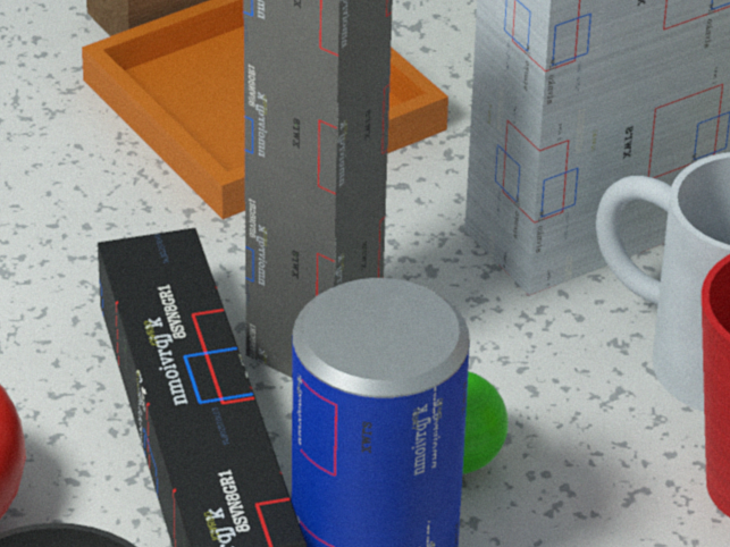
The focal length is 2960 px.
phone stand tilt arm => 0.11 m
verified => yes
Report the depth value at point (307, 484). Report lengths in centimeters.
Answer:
113
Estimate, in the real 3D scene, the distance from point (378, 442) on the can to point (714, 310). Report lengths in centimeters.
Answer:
16.2
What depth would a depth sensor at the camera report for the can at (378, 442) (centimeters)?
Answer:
109.7
